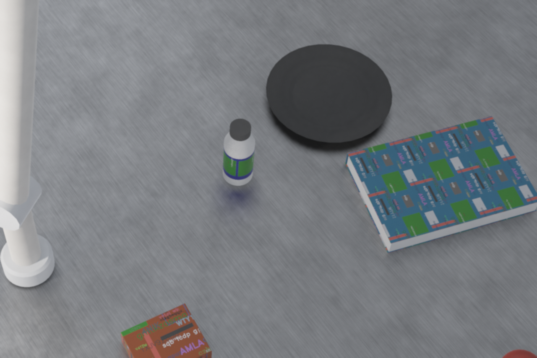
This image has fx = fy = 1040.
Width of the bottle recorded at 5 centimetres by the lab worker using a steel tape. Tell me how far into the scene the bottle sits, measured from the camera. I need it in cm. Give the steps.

Real size = 5.0 cm, as given
Edges: (223, 151), (254, 152)
Apparent size = sqrt((254 - 223)**2 + (152 - 151)**2) = 31 px
Depth = focal length * real size / apparent size = 1040 * 5.0 / 31 = 167.7 cm
